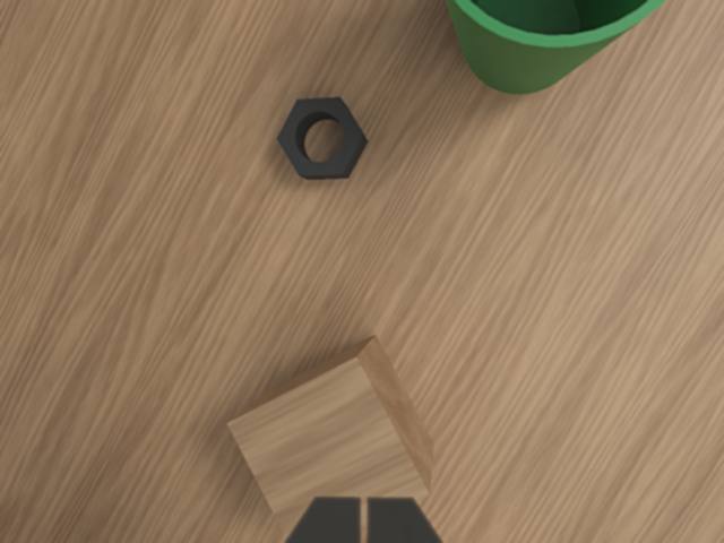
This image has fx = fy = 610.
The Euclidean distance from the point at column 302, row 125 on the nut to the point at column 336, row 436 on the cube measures 5 in.
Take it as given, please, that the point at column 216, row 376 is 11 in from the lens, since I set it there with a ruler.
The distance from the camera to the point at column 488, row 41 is 7 in.
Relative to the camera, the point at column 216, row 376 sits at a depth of 11 in.
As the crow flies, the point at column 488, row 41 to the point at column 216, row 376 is 7 in.
